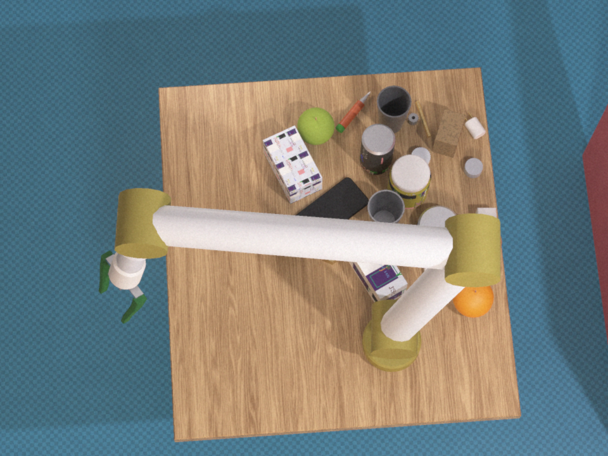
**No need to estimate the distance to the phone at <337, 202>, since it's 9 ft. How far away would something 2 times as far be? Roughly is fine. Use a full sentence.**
Going by the figure you gave, it's 18 ft.

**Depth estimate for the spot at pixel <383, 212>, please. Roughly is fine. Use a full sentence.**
The spot at pixel <383, 212> sits 9 ft from the camera.

